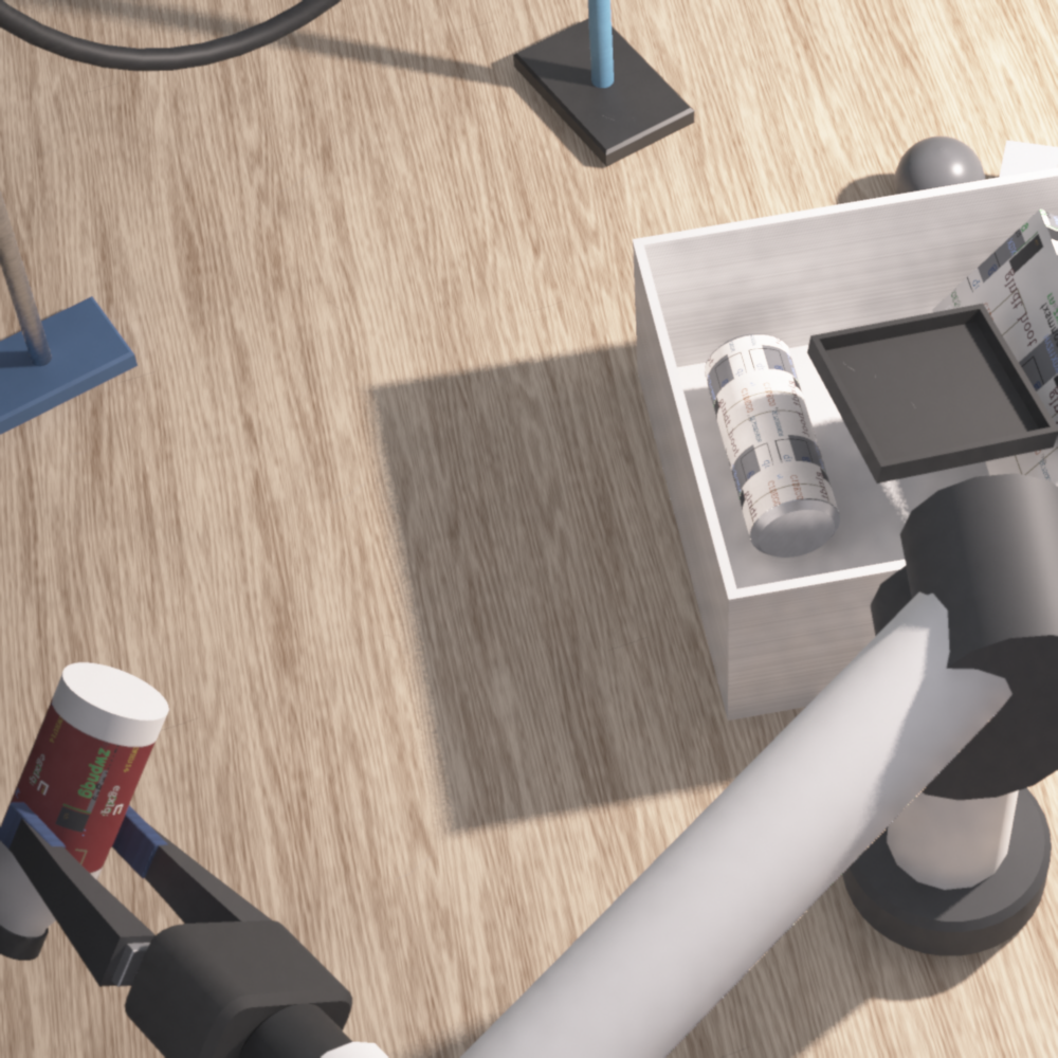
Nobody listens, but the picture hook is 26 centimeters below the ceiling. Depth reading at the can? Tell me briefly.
Estimated at 155 centimeters.
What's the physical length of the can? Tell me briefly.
Probably 14 centimeters.
